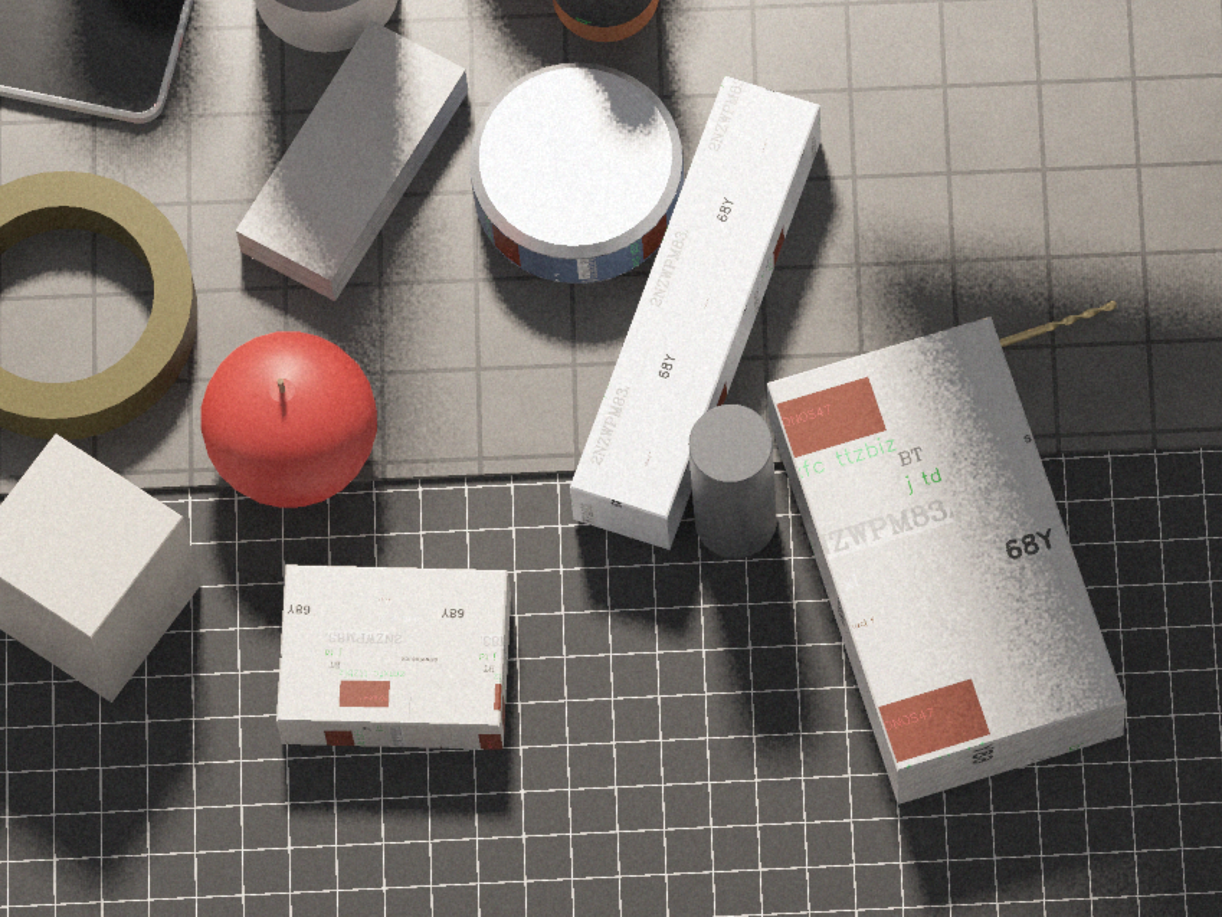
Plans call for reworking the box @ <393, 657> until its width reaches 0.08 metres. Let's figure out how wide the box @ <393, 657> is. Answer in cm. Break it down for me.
Distance from the camera ≈ 284.8 cm
Edge pixels: (281, 654), (507, 660)
Span in pixels = √((507 - 281)² + (660 - 654)²) = 226 px
Focal length ≈ 7310 px
True span = distance from the camera · span in pixels / focal length = 284.8 · 226 / 7310 = 8.8 cm
